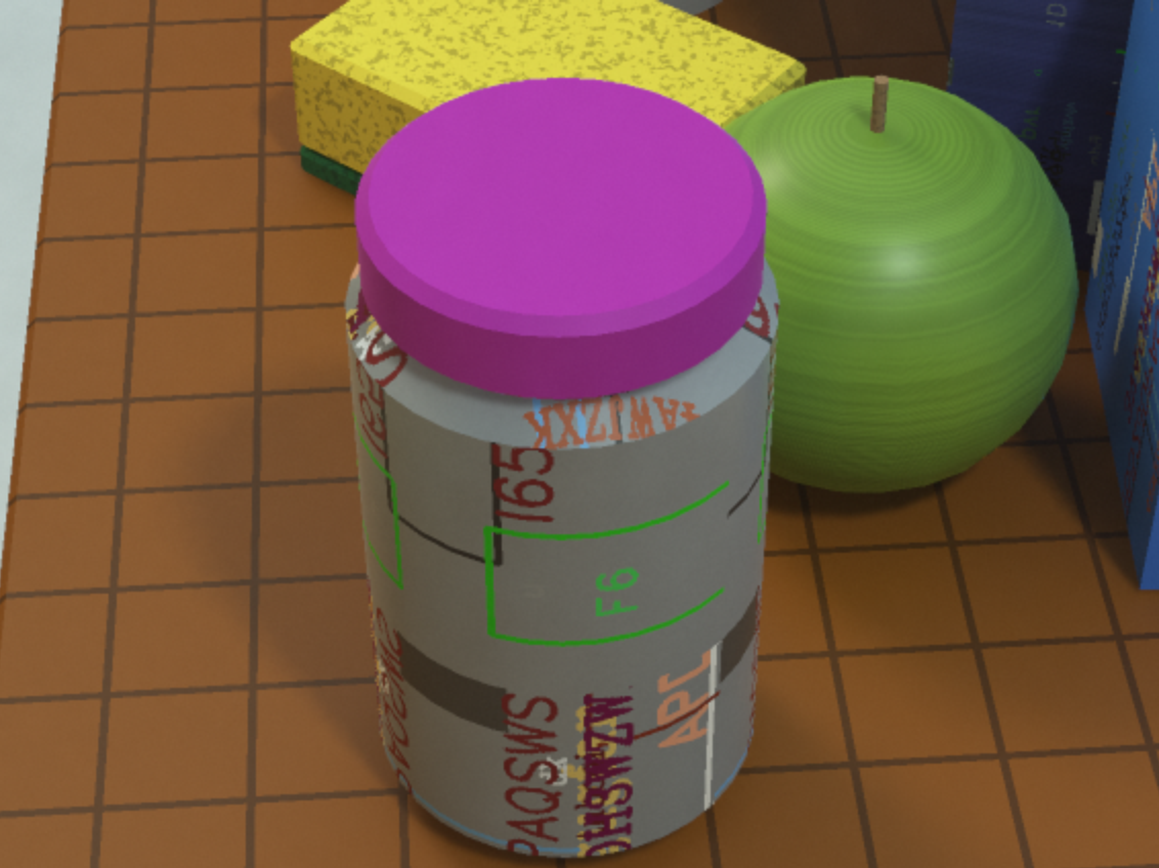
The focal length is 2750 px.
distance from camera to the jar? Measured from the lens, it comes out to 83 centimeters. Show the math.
Distance from the camera = 83.0 cm (your figure)
So the depth is 83.0 cm.
